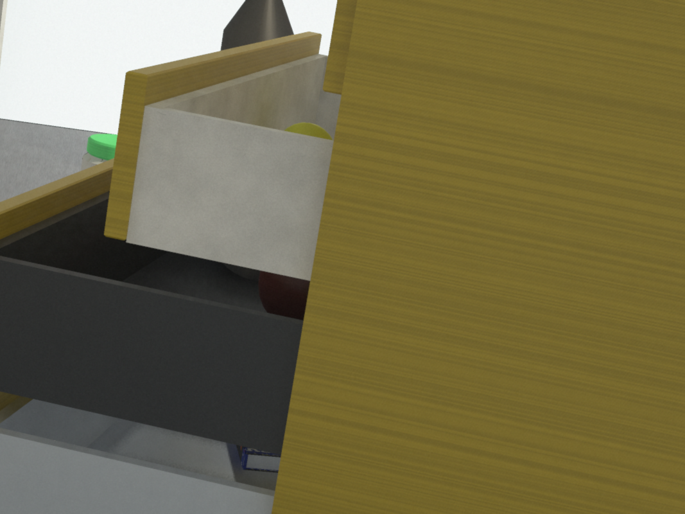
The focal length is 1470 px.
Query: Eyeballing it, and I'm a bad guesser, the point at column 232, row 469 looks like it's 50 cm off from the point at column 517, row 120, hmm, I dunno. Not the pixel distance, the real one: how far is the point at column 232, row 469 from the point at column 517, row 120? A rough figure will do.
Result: approx 39 cm
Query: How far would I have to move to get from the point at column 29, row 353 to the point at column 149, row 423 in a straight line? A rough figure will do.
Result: About 8 cm.
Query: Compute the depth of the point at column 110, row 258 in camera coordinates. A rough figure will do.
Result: Depth: 103 cm.
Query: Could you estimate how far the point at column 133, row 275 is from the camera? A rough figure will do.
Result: About 109 cm from the camera.
